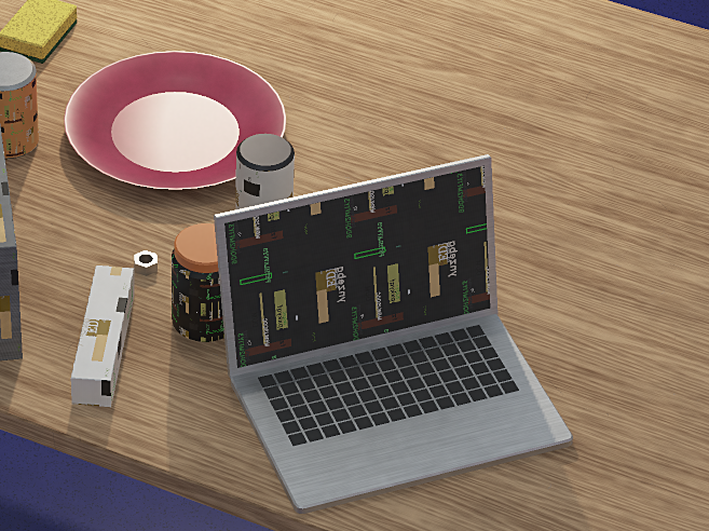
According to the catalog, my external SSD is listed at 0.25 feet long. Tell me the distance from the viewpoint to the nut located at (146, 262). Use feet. approx. 10.8 feet
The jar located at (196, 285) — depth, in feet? approx. 10.3 feet
